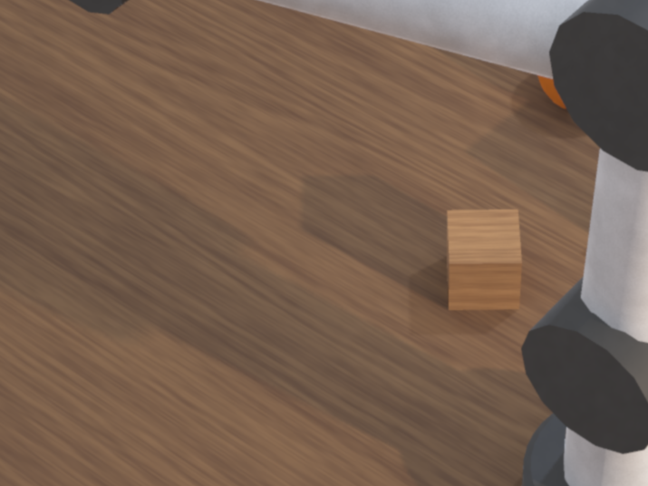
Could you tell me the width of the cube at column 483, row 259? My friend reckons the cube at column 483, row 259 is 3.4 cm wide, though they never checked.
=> 4.4 cm
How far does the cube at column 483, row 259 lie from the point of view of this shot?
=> 109.4 cm
